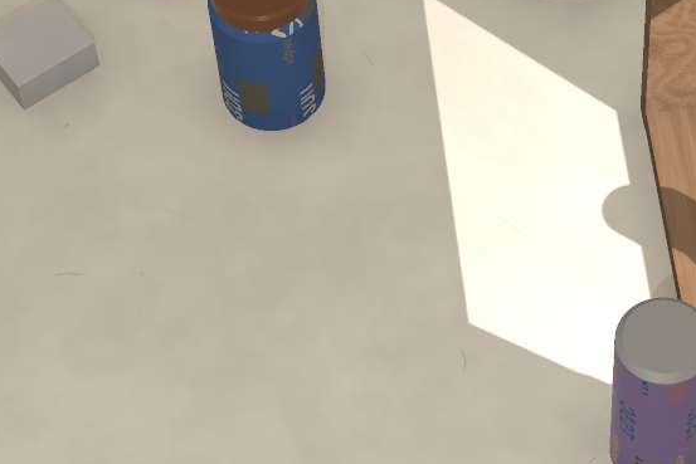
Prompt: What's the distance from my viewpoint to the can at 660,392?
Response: It's about 1.5 metres away.

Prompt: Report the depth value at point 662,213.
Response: 1.69 metres, roughly.

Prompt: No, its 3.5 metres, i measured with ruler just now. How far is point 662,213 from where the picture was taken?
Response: It's 3.5 metres, as stated.

